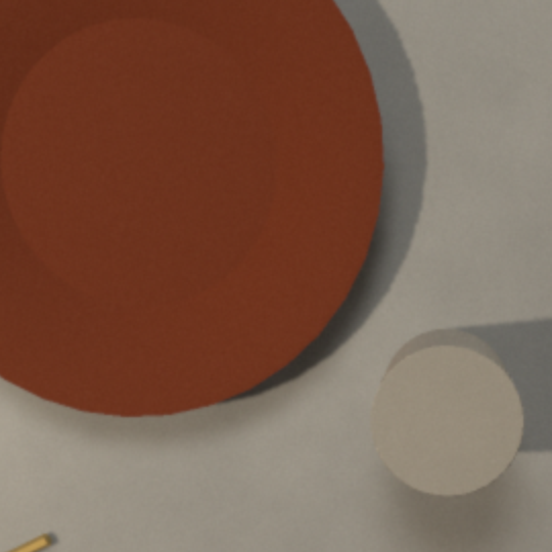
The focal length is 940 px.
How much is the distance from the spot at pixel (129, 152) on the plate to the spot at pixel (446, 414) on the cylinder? 6.1 inches
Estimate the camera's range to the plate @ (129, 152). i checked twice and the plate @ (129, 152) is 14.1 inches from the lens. 14.1 inches
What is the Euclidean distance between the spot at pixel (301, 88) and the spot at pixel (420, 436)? 5.2 inches
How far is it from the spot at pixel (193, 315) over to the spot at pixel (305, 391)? 2 inches
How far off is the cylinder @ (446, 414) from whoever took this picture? 11.1 inches
